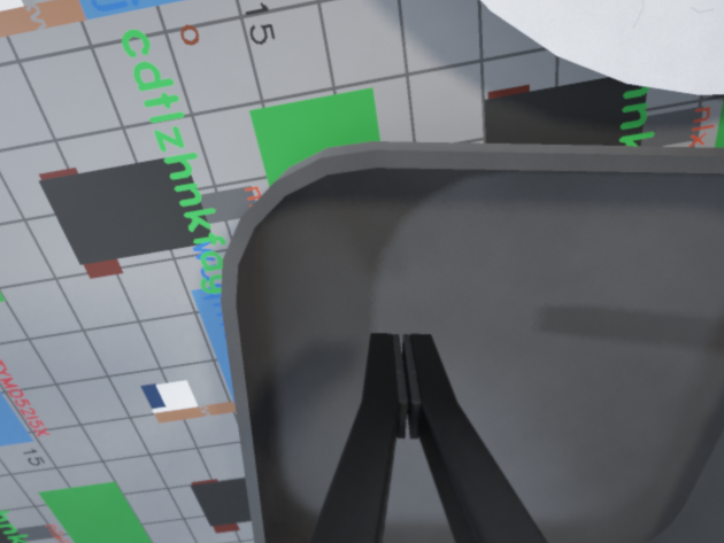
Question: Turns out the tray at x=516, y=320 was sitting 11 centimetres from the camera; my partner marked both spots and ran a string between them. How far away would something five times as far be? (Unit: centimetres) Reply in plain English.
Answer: It works out to 55 cm.

